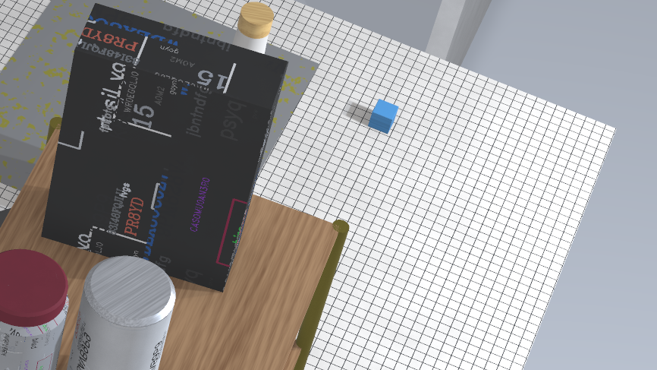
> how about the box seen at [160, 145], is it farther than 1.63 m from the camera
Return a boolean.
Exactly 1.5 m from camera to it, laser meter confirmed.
False
